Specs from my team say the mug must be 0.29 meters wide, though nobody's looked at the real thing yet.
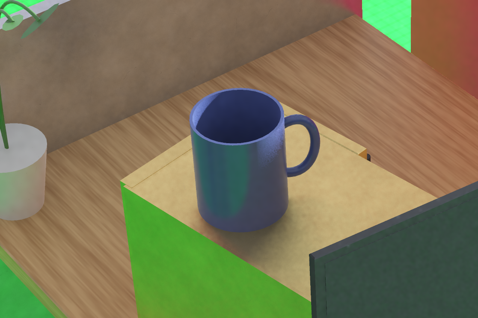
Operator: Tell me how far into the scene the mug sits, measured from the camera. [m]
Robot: 1.65 m.
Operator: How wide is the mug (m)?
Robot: I'd estimate 0.13 m.
